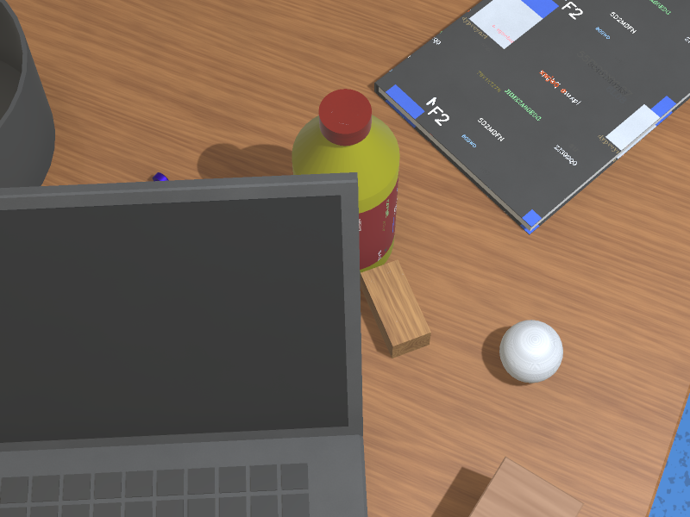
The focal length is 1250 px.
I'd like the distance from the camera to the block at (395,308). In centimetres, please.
80.2cm.

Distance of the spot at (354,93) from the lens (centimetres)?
71cm.

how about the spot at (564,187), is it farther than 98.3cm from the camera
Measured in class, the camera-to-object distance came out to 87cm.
No.

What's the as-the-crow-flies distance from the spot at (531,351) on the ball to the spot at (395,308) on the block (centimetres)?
9.4cm.

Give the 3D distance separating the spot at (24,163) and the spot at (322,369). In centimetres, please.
26.2cm.

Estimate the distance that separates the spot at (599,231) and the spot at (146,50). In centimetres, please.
36.1cm.

